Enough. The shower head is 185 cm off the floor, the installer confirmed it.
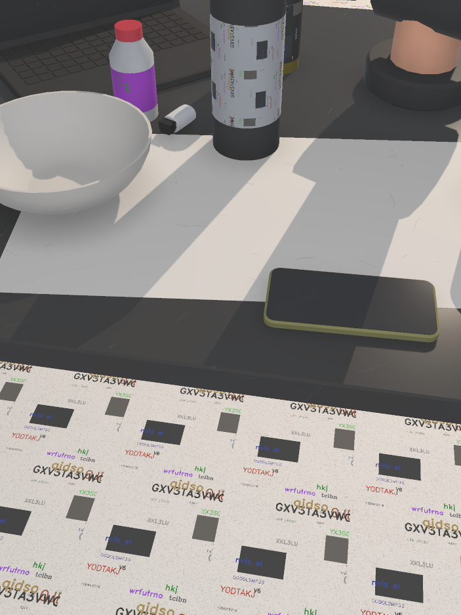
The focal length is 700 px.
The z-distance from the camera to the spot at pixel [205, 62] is 92 cm.
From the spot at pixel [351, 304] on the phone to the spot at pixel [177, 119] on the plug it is 34 cm.
